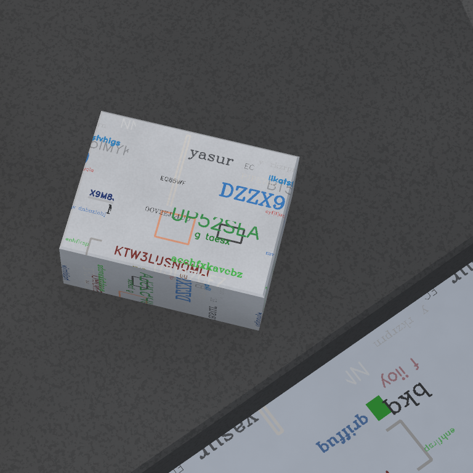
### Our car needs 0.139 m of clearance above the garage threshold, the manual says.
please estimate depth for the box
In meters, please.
~0.613 m.

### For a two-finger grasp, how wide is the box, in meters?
~0.076 m.

